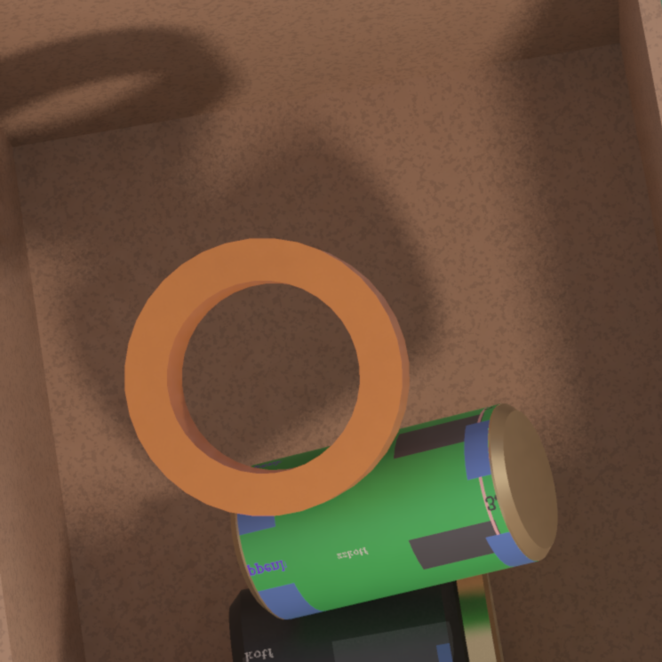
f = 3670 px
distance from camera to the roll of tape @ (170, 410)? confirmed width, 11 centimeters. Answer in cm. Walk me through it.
Physical size = 11.0 cm (from the question)
Opposite edges: (132, 333), (400, 422)
Size in the image = √((400 − 132)² + (422 − 333)²) = 282 px
Depth = focal length × physical size / size in the image = 3670 × 11.0 / 282 = 143.2 cm
